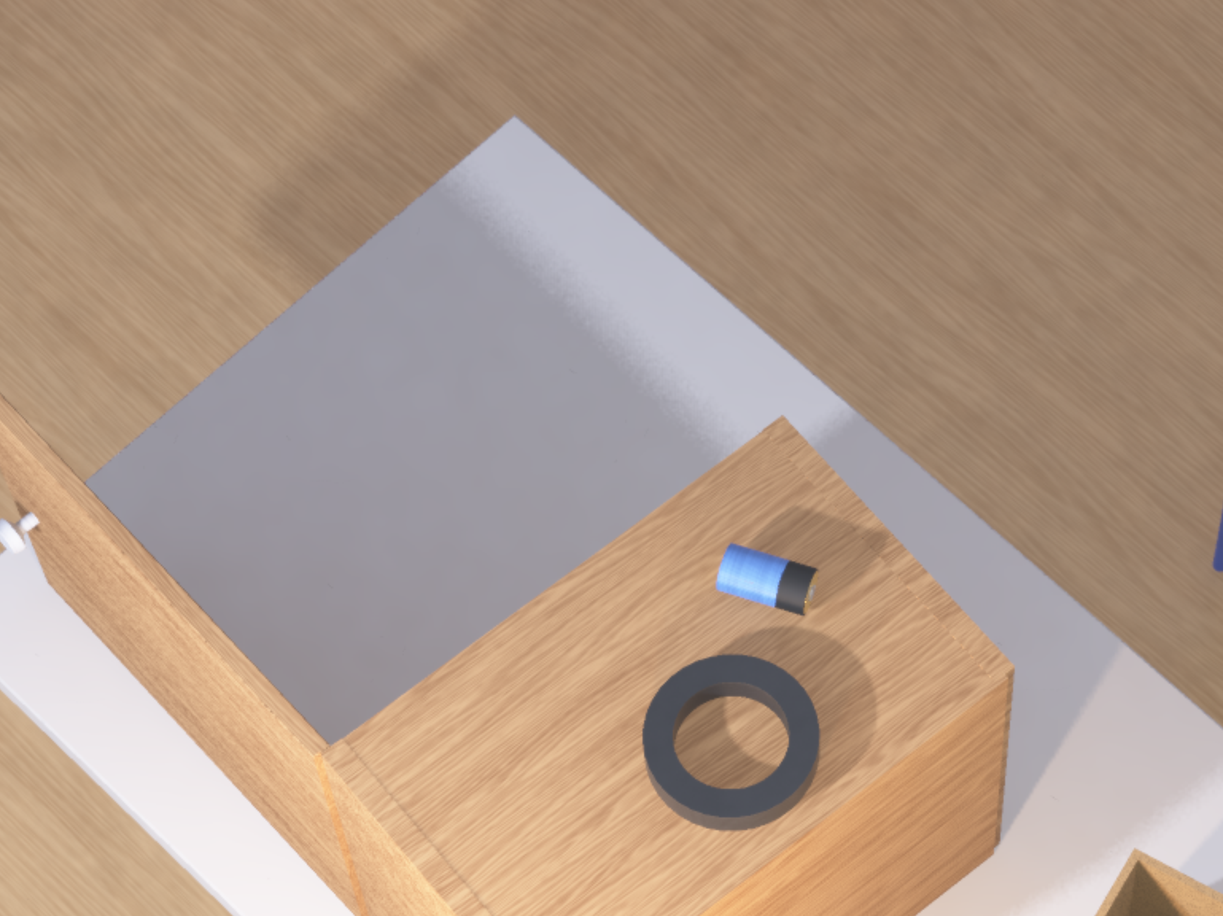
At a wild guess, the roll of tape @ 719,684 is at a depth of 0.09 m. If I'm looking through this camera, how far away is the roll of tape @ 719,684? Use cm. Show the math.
True size: about 11.5 cm
Endpoints: (643, 742), (819, 742)
Apparent size = 819 - 643 = 176 px
Focal length: about 4220 px
Depth = focal length * true size / apparent size = 4220 * 11.5 / 176 = 275.7 cm
